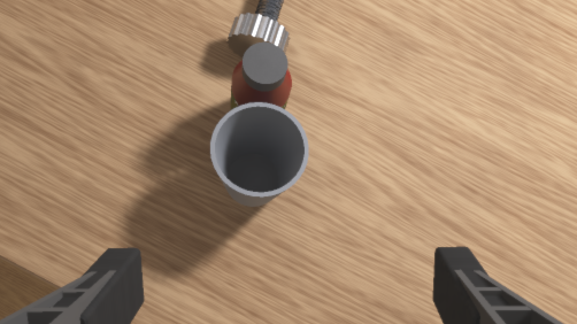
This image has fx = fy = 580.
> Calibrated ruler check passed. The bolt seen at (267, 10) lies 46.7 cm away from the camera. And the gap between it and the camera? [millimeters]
467mm, as you mentioned.
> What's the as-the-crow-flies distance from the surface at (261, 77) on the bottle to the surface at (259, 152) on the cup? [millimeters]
It comes to 96mm.
